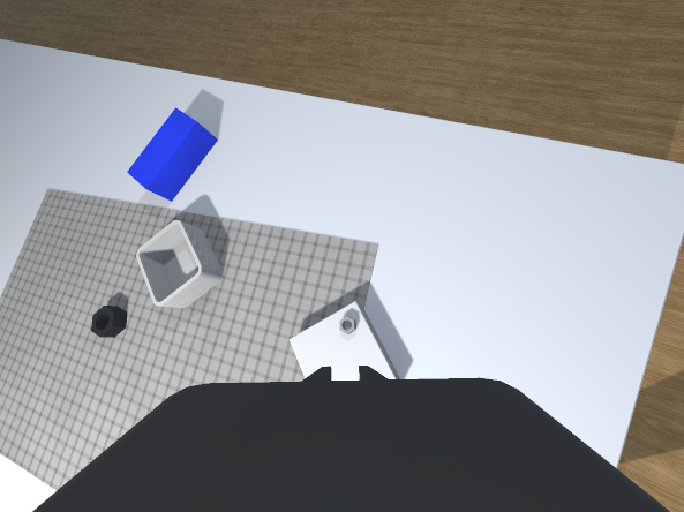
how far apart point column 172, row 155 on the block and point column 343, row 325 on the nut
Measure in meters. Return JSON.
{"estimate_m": 0.346}

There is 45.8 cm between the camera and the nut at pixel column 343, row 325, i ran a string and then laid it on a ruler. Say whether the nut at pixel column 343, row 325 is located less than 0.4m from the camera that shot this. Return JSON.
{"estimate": false}

